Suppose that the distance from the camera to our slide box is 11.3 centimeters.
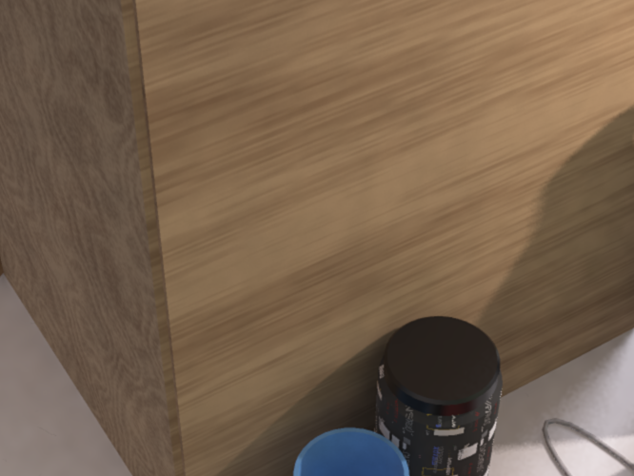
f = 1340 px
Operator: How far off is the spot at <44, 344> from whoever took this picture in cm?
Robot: Approx. 105.4 cm
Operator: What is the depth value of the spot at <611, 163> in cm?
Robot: Approx. 90 cm
